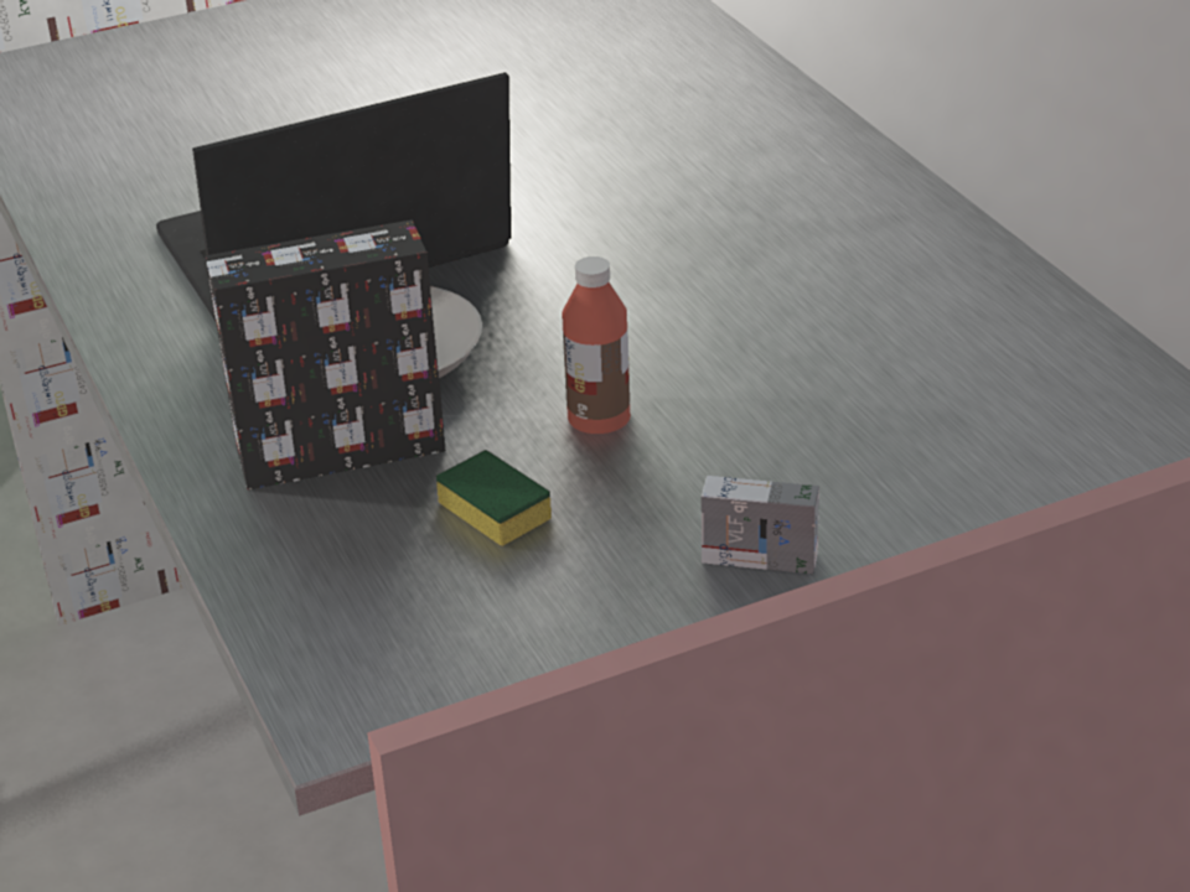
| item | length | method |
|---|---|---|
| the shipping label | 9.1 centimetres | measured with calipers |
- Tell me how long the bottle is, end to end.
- ~16 centimetres.
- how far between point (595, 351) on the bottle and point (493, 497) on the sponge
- ~16 centimetres.
